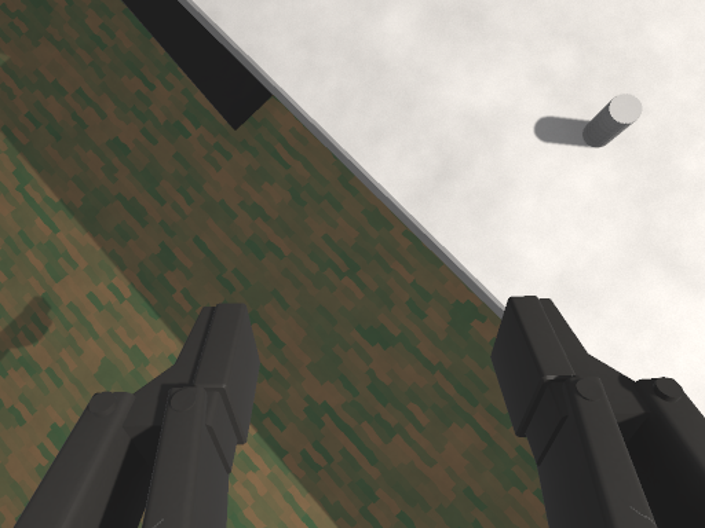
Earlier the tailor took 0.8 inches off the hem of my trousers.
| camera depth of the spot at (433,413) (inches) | 39.7 |
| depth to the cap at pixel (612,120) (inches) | 8.5 |
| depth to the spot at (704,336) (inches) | 8.9 |
